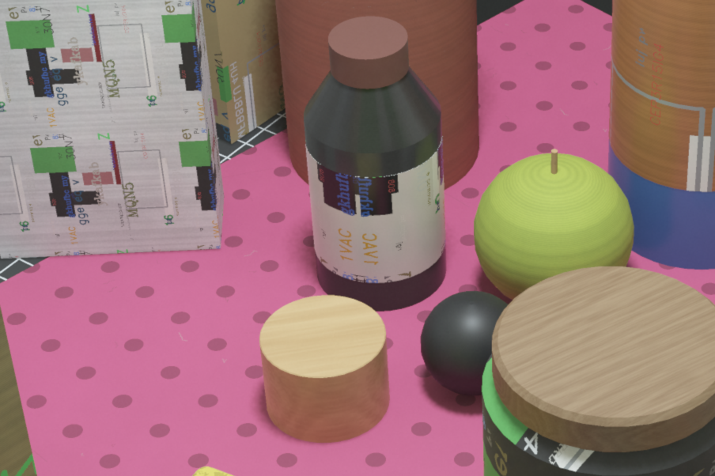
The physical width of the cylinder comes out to 5 cm.
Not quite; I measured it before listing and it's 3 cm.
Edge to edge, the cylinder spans 3 cm.
